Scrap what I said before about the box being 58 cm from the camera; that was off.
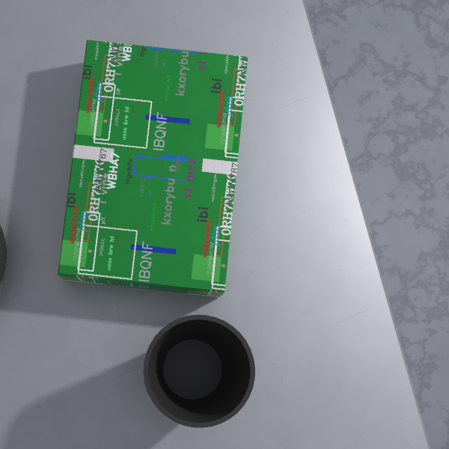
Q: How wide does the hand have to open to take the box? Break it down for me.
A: Distance ≈ 66.5 cm
Edges: (72, 159), (235, 177)
Size in the image = √((235 - 72)² + (177 - 159)²) = 164 px
Focal length ≈ 960 px
Real size = distance · size in the image / focal length = 66.5 · 164 / 960 = 11.4 cm
